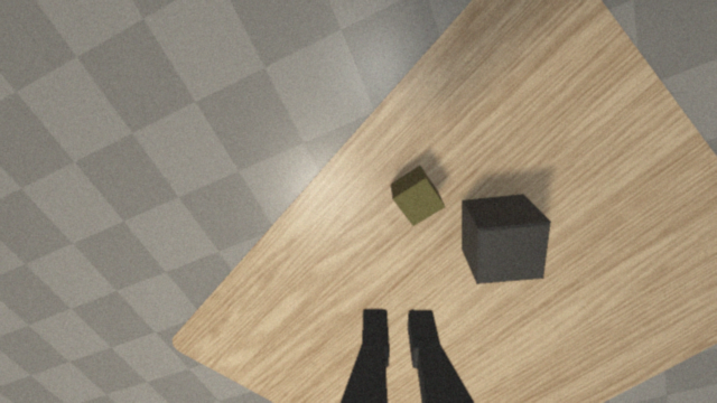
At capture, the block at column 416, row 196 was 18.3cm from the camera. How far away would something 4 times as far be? 73.2cm.
